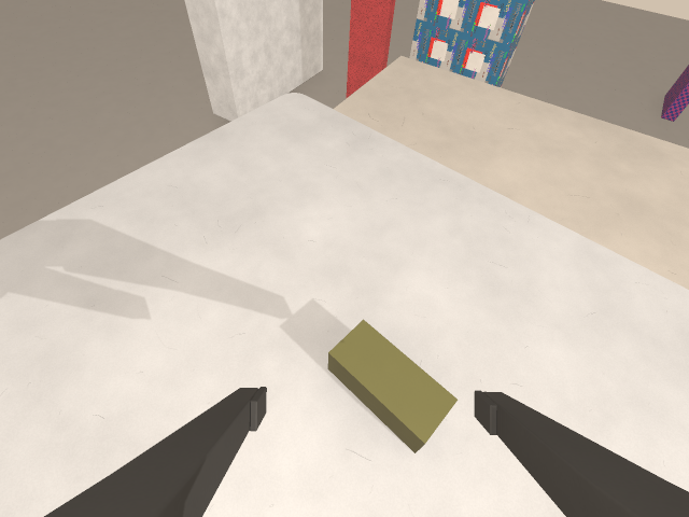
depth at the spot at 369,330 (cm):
19.7
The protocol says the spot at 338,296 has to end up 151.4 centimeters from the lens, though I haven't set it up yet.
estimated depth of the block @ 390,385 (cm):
17.9
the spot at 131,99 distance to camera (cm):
192.5
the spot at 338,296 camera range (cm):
23.5
